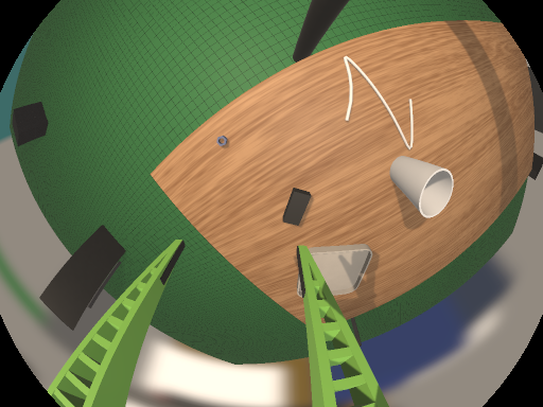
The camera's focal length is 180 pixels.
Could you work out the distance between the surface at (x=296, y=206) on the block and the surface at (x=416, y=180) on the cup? roughly 17.4 cm
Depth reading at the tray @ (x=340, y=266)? Looks like 34.6 cm.
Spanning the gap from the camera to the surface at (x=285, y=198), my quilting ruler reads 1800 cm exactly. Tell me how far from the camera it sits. That 1800 cm doesn't fit this picture. I'd estimate 27.7 cm.
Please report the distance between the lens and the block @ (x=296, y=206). Roughly 26.6 cm.
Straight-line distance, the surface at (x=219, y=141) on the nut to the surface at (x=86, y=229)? Estimated: 278 cm.
